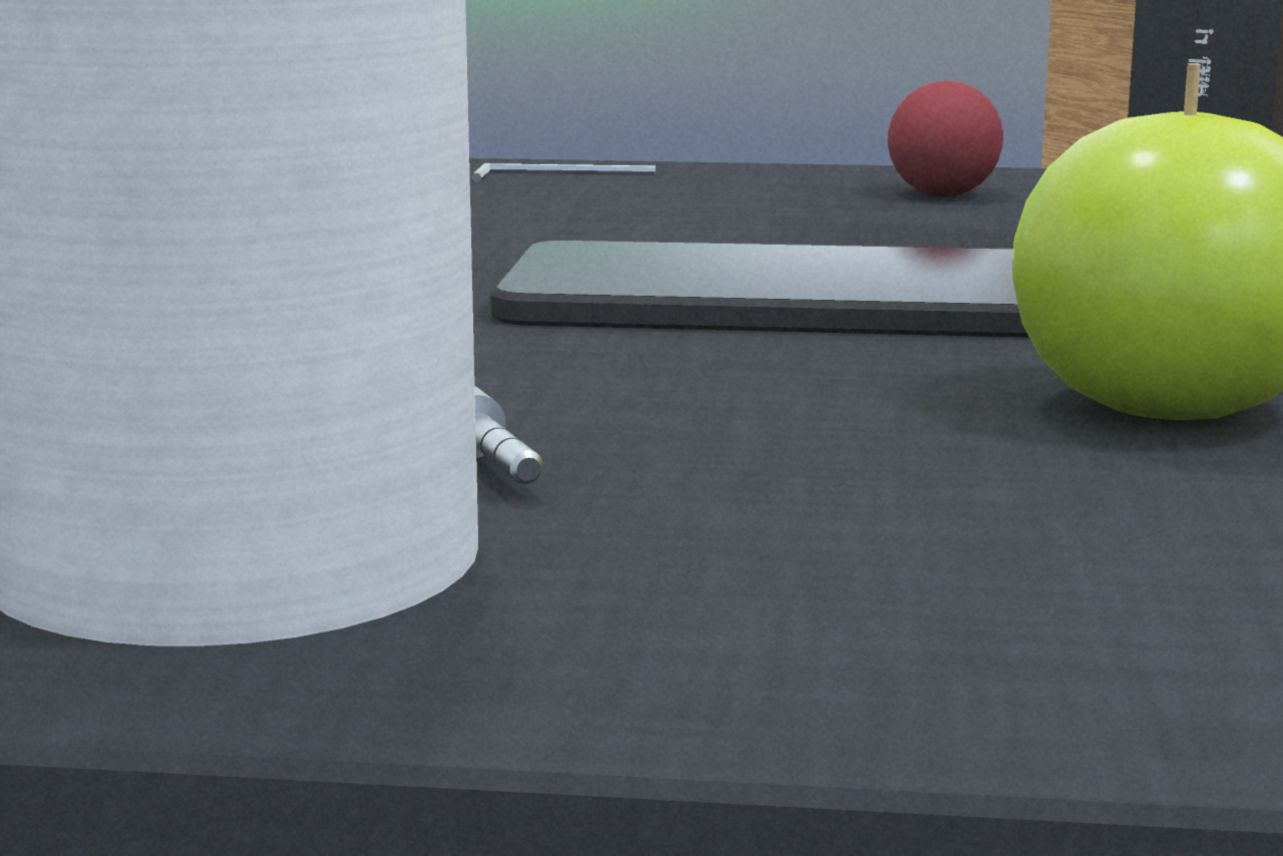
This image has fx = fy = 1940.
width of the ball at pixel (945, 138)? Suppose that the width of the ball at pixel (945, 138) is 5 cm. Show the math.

Physical span ≈ 5.0 cm (from the question)
No estimate is needed, so the answer is 5.0 cm.
